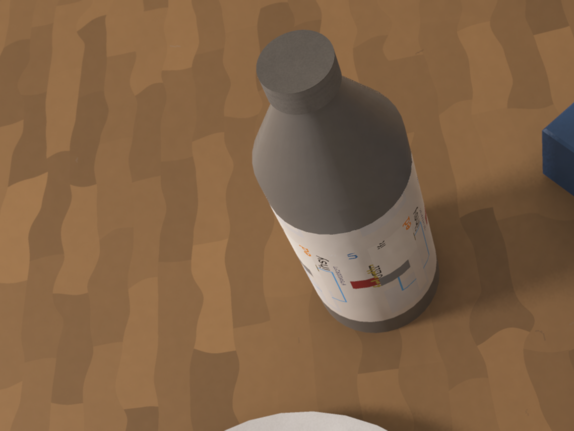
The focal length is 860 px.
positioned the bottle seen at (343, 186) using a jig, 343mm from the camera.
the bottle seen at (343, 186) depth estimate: 343mm
